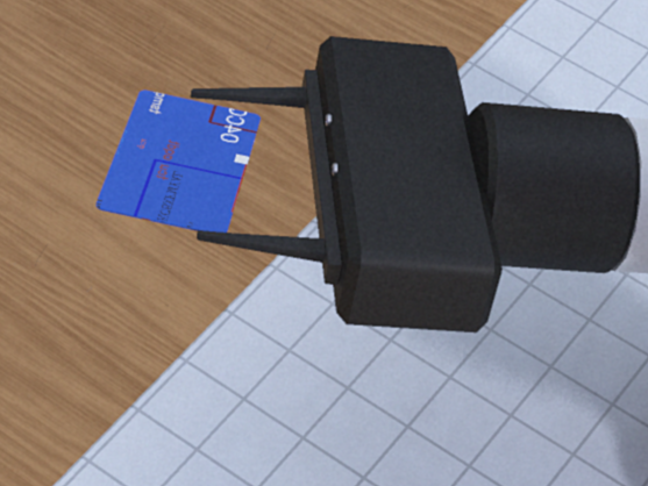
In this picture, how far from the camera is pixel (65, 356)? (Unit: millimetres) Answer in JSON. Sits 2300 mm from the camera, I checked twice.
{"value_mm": 2300}
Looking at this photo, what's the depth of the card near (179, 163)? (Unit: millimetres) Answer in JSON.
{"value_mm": 976}
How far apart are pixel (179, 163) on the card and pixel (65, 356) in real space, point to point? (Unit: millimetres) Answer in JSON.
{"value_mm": 1356}
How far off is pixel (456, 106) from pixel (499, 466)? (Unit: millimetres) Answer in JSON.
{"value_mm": 220}
